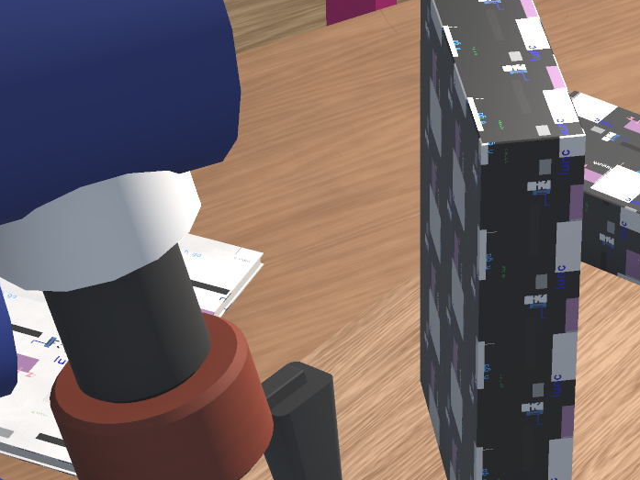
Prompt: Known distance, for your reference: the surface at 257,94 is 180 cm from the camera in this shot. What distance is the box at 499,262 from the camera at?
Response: 132 cm

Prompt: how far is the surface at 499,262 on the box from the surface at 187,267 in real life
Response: 36 cm

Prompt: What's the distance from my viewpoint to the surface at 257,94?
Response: 180 cm

